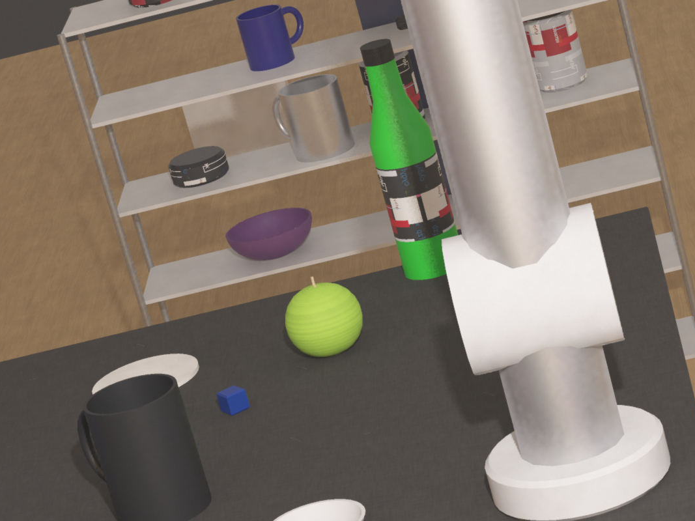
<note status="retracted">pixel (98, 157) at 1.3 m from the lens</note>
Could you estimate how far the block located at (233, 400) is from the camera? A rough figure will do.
The distance between the lens and the block located at (233, 400) is 2.6 m.
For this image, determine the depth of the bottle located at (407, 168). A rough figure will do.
Seen from the camera, the bottle located at (407, 168) lies at a depth of 2.7 m.
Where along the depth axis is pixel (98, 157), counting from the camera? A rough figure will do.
Pixel (98, 157) has a depth from the camera of 4.1 m.
